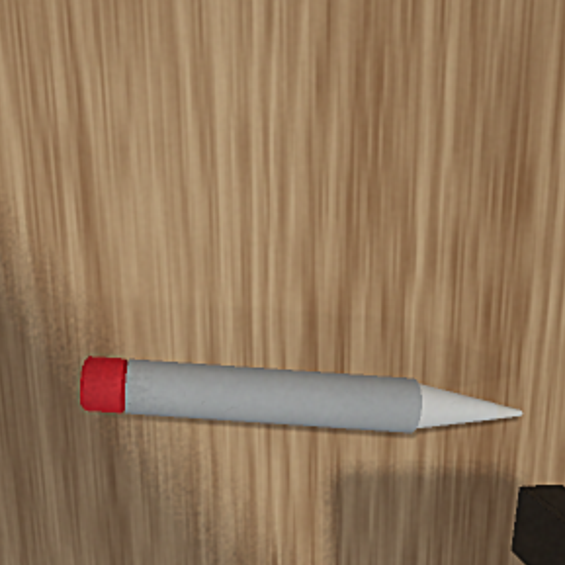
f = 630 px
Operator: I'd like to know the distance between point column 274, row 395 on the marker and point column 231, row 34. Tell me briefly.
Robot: Straight line: 0.083 m.
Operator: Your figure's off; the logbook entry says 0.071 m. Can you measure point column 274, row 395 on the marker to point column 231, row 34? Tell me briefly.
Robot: Straight line: 0.071 m.
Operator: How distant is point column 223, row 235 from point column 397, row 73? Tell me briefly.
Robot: 0.046 m
